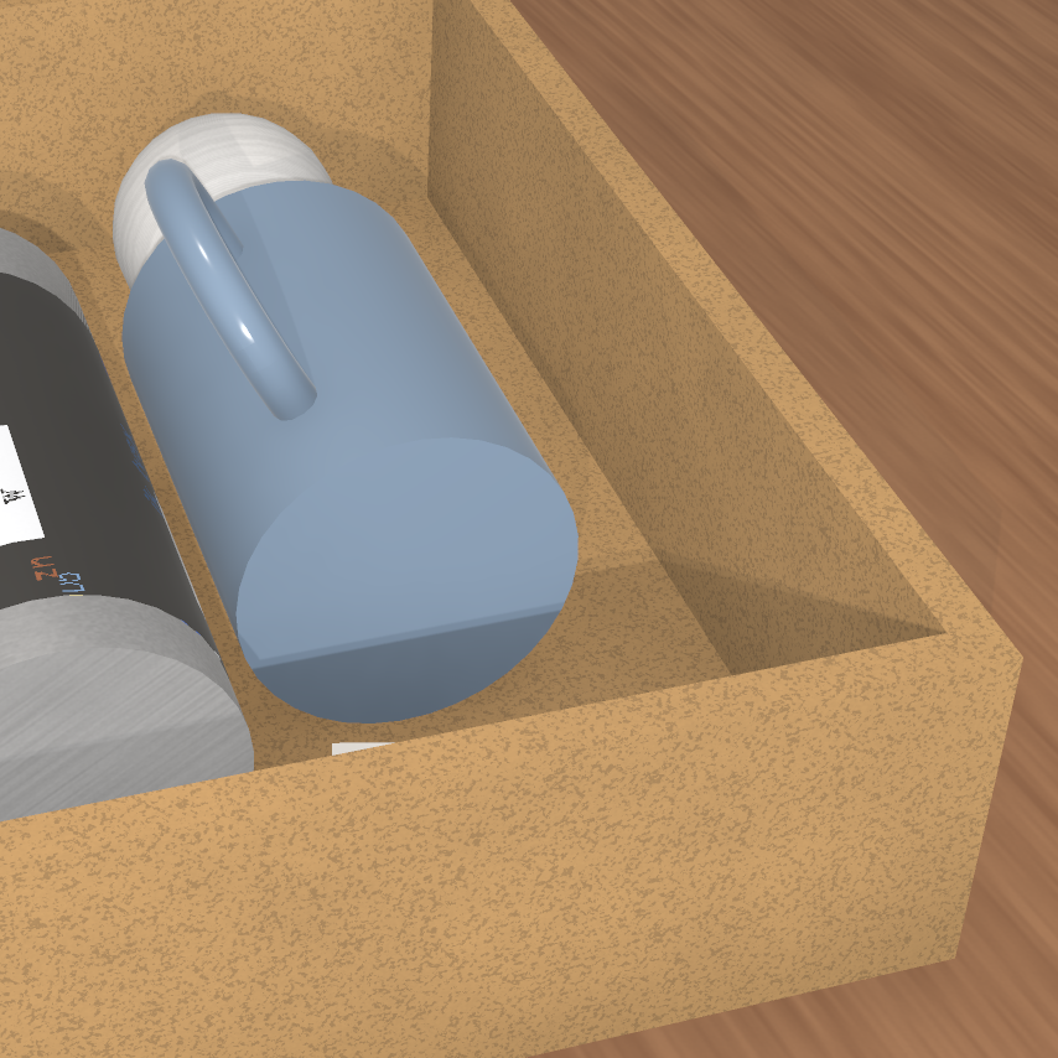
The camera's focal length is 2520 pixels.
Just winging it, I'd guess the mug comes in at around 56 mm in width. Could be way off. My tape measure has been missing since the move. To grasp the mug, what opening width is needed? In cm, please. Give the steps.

Depth ≈ 52.2 cm
Edges: (174, 486), (483, 360)
Apparent size = √((483 − 174)² + (486 − 360)²) = 334 px
Physical size = depth × apparent size / focal length = 52.2 × 334 / 2520 = 6.9 cm
